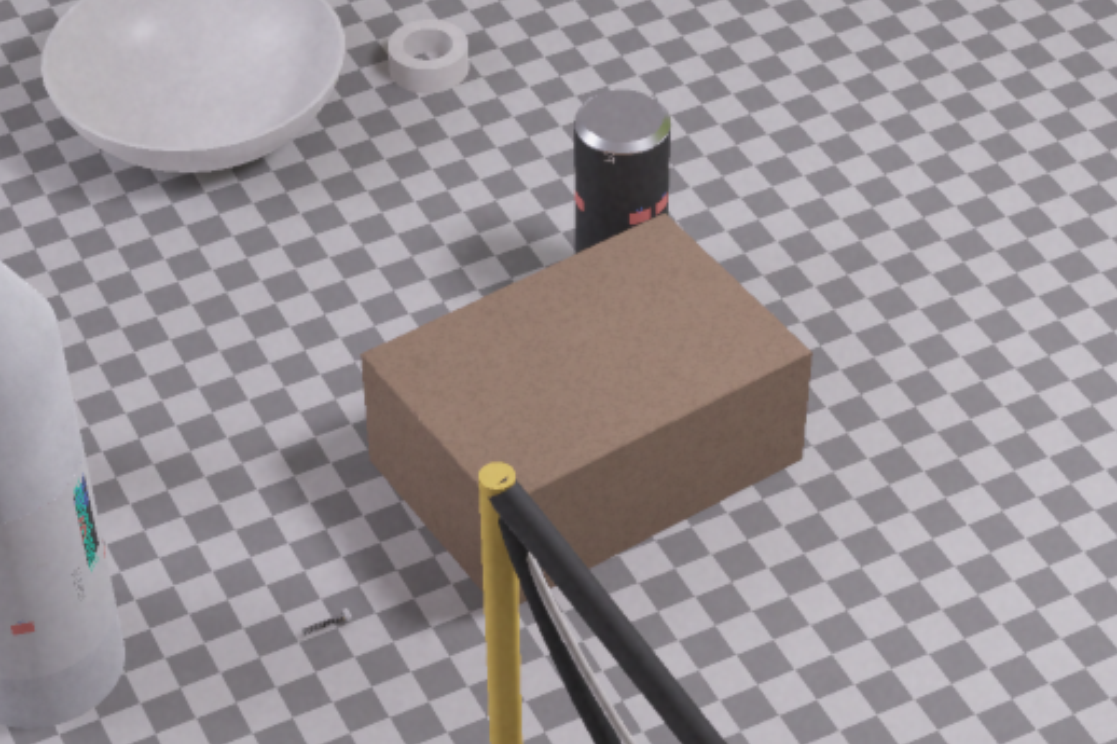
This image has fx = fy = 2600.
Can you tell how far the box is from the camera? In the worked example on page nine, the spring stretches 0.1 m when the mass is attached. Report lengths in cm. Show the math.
Physical span ≈ 15.6 cm
Opposite edges: (530, 275), (651, 535)
Span in the image = √((651 - 530)² + (535 - 275)²) = 287 px
Depth = focal length × physical span / span in the image = 2600 × 15.6 / 287 = 141.3 cm
